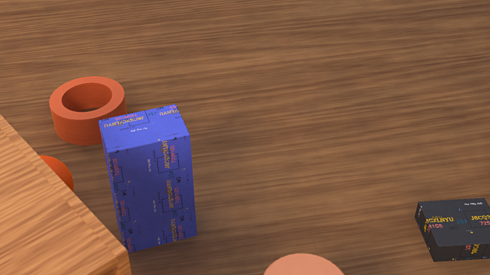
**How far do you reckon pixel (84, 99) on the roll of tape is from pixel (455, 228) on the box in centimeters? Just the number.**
57

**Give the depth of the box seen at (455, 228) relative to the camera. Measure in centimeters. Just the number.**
72

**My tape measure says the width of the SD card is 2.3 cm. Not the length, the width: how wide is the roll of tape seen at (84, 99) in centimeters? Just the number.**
11

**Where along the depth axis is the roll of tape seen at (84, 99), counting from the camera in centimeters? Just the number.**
97

